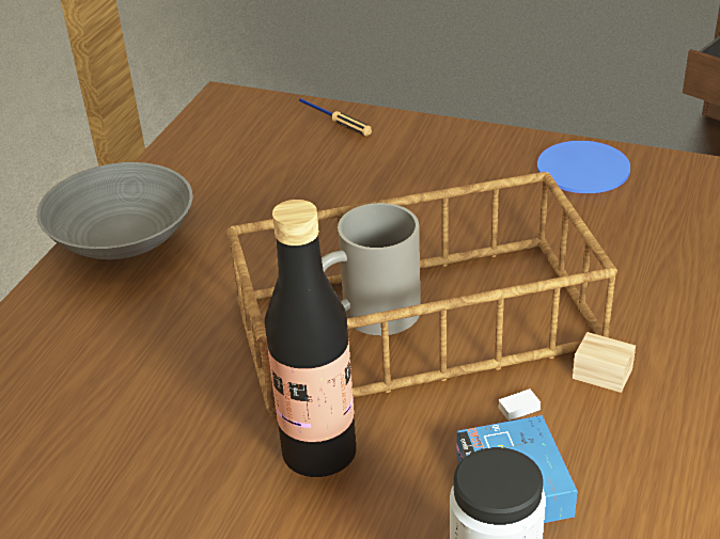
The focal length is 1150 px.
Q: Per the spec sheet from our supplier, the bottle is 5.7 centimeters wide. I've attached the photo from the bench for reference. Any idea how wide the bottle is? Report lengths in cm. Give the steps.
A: Physical span ≈ 5.7 cm (given)
No estimate is needed, so the answer is 5.7 cm.
